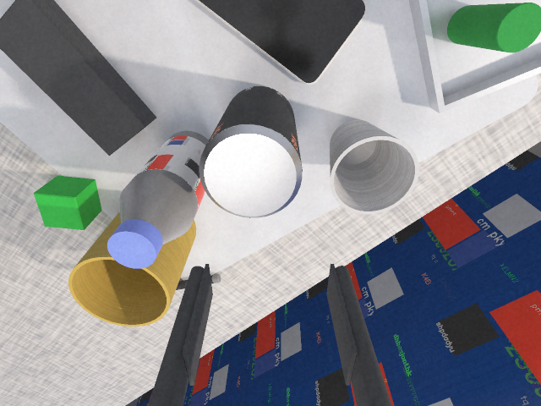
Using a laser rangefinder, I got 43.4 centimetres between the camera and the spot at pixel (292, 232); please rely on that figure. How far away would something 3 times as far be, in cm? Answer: That comes to 130.2 centimetres.
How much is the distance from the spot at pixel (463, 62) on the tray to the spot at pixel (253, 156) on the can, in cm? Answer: 25.2 centimetres
